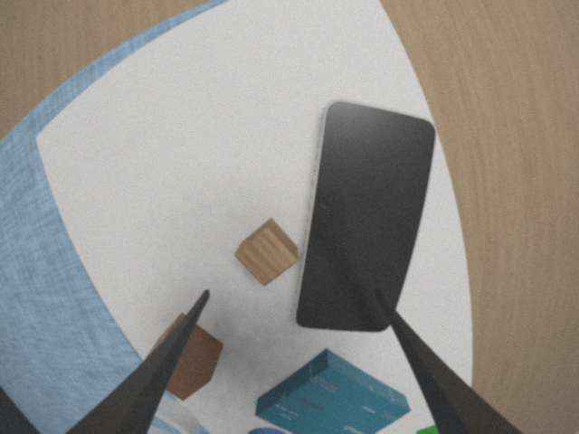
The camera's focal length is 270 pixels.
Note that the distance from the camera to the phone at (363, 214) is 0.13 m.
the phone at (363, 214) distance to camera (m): 0.13
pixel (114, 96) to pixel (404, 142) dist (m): 0.16
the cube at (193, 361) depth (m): 0.13
